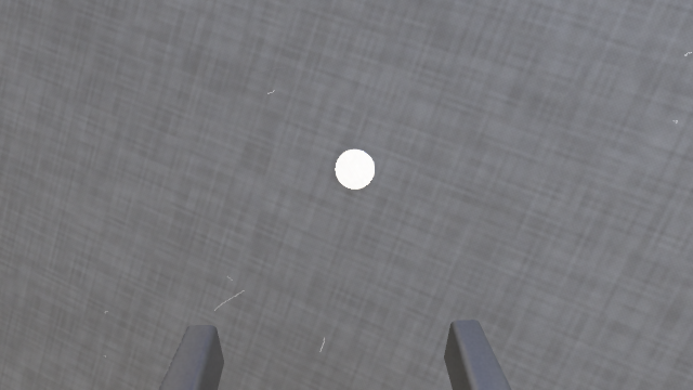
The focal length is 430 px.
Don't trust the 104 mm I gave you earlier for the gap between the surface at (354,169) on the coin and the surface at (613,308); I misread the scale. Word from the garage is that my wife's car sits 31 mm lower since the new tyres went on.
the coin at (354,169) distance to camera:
199 mm
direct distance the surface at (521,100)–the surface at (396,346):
126 mm
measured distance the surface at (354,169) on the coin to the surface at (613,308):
127 mm
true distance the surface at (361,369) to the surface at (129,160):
162 mm
